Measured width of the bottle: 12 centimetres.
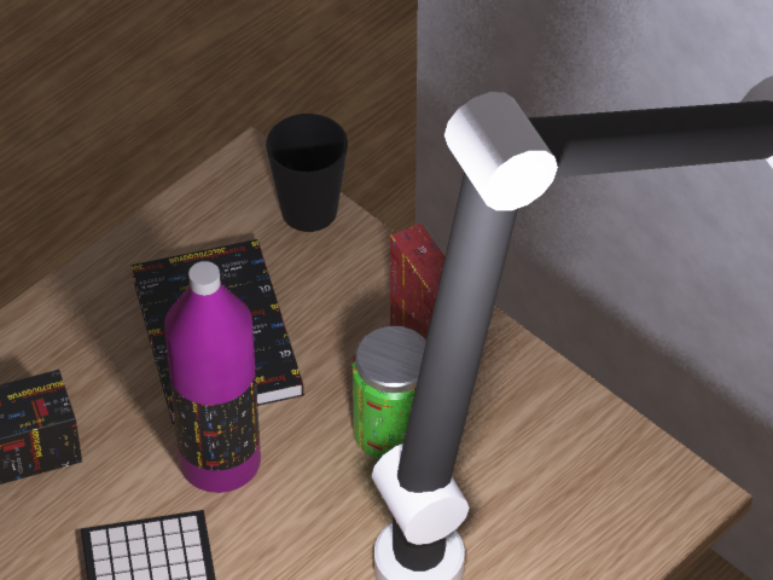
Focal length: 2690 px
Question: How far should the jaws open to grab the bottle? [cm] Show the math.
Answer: Actual span = 12.0 cm (given)
Answer: 12.0 cm
